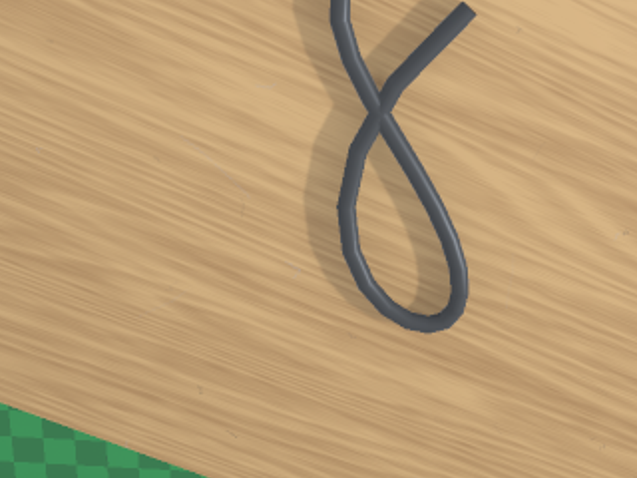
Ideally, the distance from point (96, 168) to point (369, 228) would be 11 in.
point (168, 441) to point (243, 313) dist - 2.5 in
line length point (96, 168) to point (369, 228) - 3.6 in
